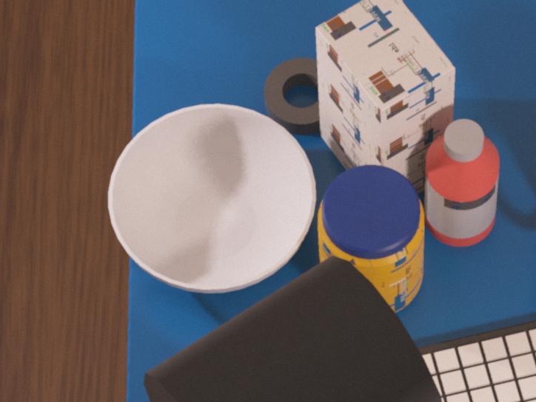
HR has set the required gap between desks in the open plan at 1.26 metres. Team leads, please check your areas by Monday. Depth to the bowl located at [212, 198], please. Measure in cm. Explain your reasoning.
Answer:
Actual size ≈ 16.2 cm
Opposite edges: (109, 198), (315, 198)
Size in the image = 315 - 109 = 206 px
Focal length ≈ 2750 px
Depth = focal length × actual size / size in the image = 2750 × 16.2 / 206 = 216.3 cm
